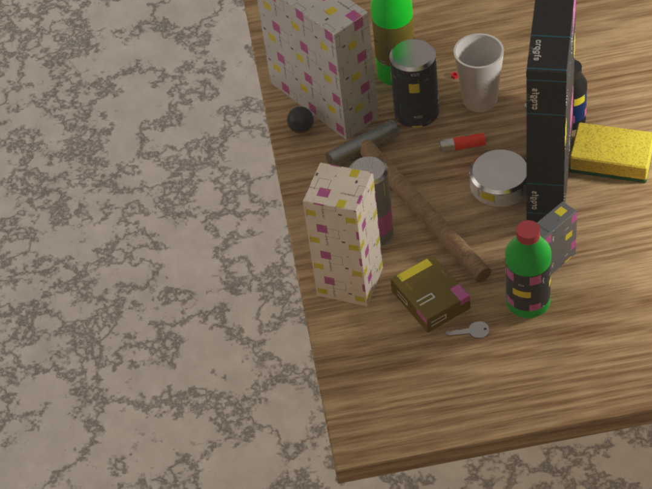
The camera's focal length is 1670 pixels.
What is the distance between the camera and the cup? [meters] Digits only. 2.37
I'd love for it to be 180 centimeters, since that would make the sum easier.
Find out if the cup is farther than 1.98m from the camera yes
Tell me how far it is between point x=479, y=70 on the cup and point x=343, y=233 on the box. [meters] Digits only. 0.39
